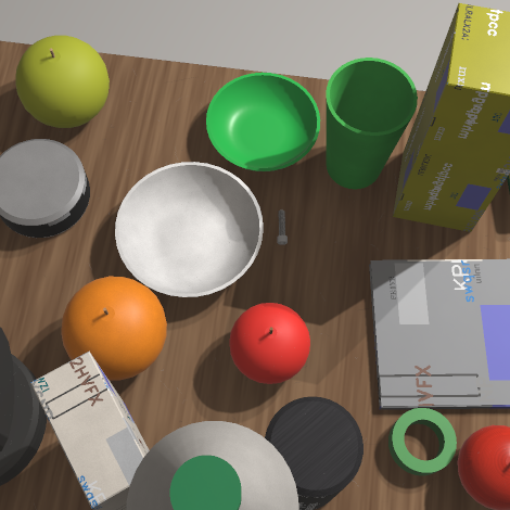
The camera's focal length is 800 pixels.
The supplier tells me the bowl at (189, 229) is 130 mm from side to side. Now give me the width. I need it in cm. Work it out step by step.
Physical span = 13.0 cm, as given
There's nothing to calculate: the width is 13.0 cm.
